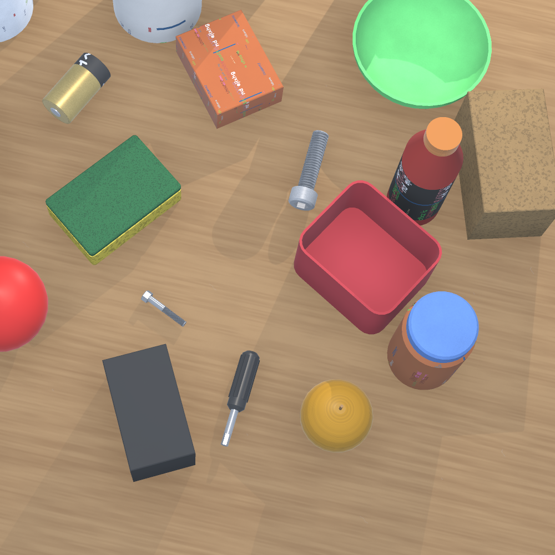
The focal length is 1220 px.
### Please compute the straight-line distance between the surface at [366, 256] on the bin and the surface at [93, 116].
28.9 cm

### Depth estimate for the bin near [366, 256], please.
112.2 cm

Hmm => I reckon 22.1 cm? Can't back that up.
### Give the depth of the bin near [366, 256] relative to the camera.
112.2 cm

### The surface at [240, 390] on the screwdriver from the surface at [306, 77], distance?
32 cm

